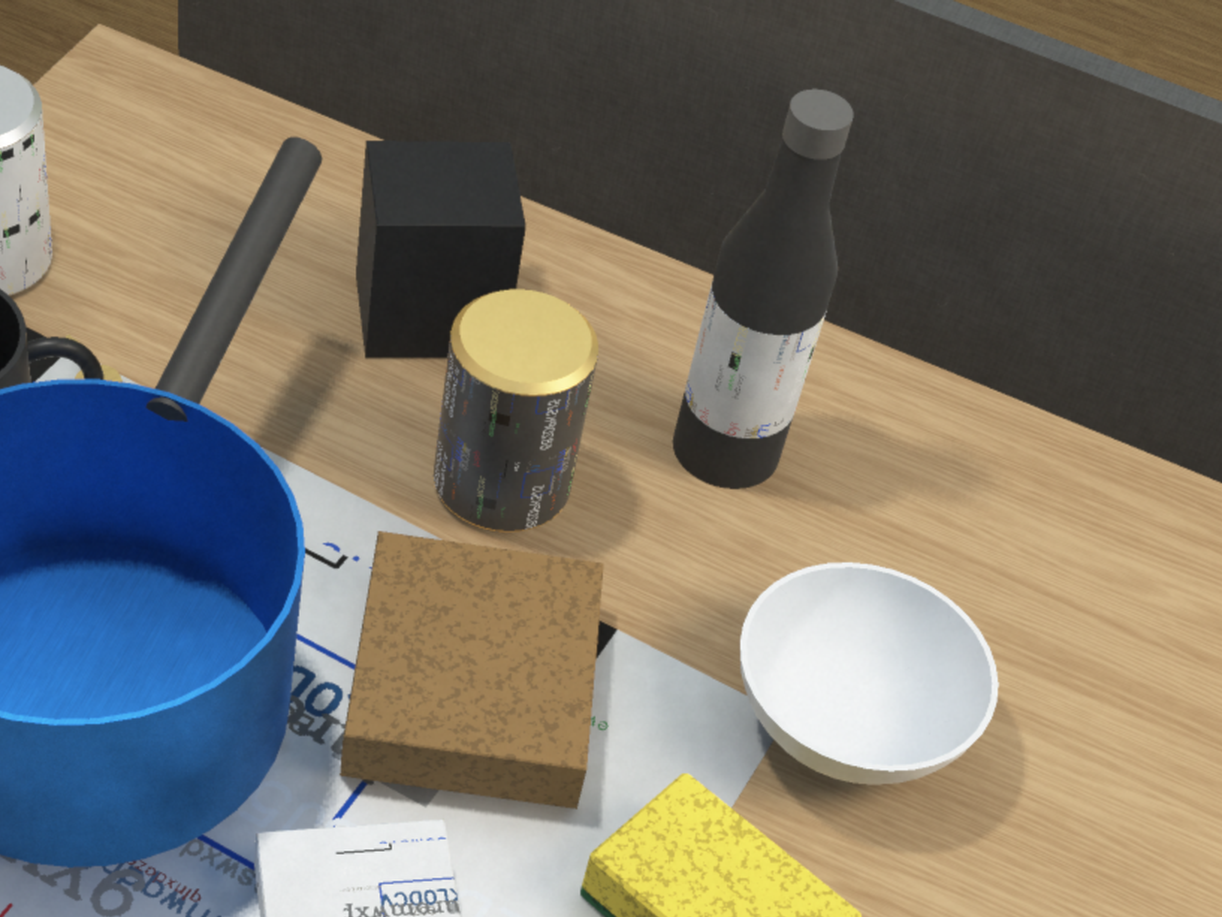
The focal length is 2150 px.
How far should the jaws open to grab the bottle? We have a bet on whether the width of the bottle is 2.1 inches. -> Roughly 2.3 inches.
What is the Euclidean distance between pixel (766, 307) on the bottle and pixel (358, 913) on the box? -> Roughly 14.4 inches.
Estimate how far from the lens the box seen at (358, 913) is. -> Roughly 37.4 inches.
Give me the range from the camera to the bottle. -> Roughly 42 inches.
